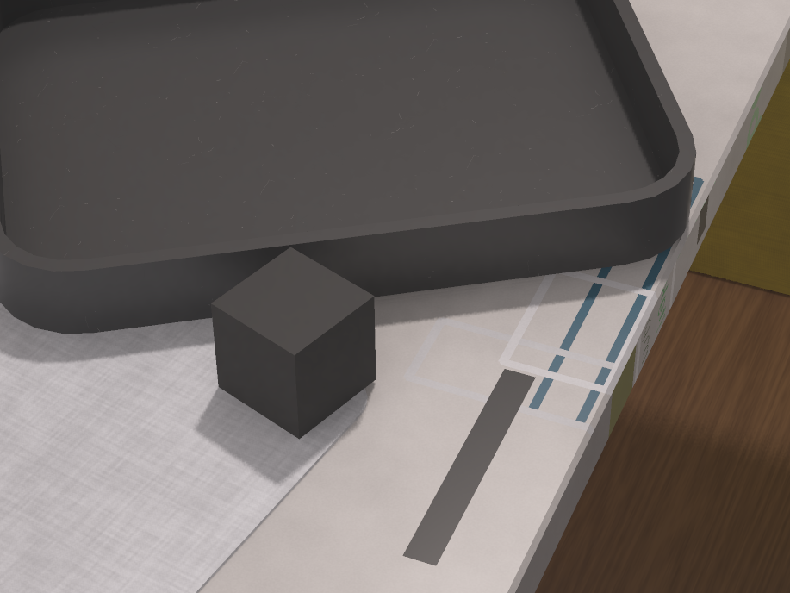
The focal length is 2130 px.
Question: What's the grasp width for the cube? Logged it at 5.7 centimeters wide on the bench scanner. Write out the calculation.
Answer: Physical size = 5.7 cm, as given
No estimate is needed, so the answer is 5.7 cm.
